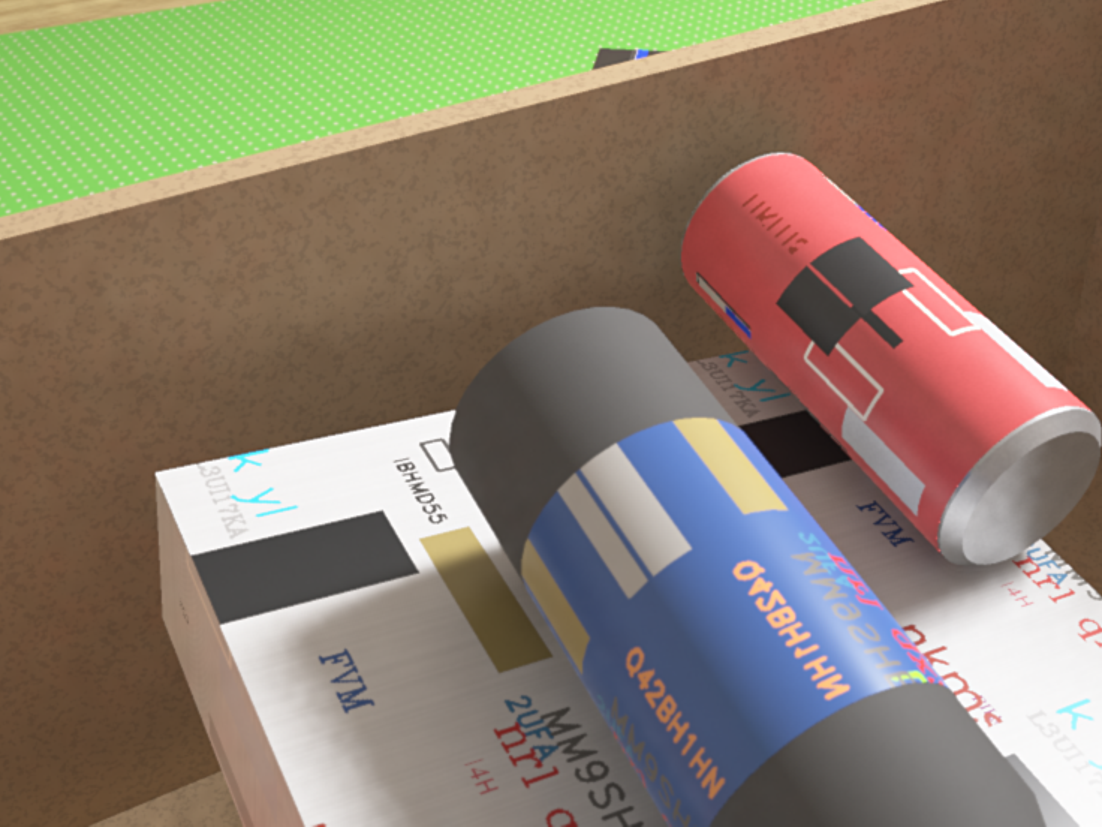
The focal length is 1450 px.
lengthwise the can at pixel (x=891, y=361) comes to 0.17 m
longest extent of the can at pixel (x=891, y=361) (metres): 0.17
